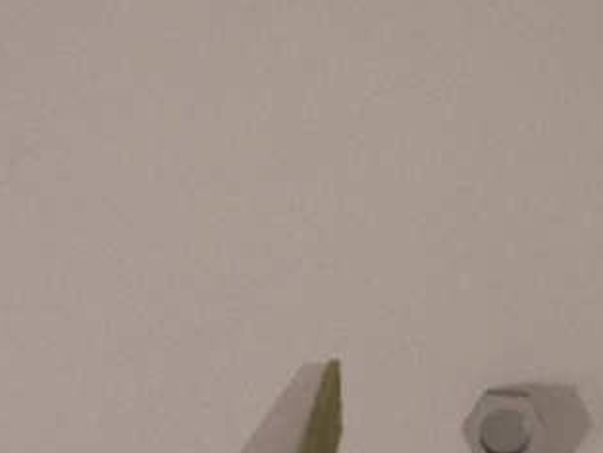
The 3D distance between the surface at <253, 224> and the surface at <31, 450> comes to 5.4 cm.
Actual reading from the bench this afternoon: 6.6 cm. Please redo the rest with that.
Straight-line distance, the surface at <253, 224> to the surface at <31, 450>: 6.6 cm.
